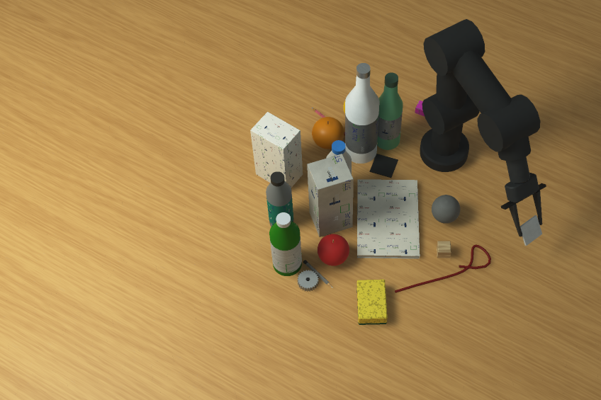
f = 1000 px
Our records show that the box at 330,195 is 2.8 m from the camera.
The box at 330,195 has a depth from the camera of 2.8 m.
